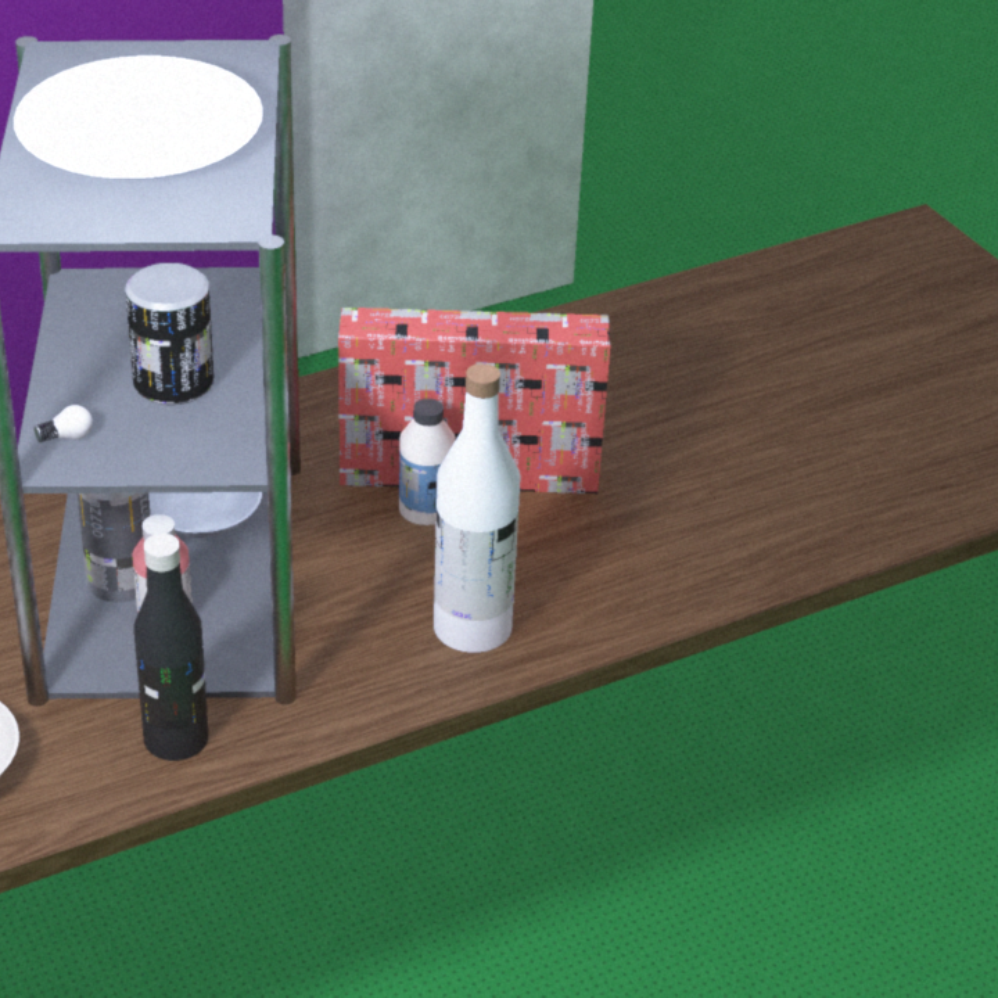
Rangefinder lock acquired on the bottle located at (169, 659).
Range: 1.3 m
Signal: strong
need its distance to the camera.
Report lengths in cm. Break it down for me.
Depth ≈ 130.0 cm (your figure)
Answer: 130.0 cm
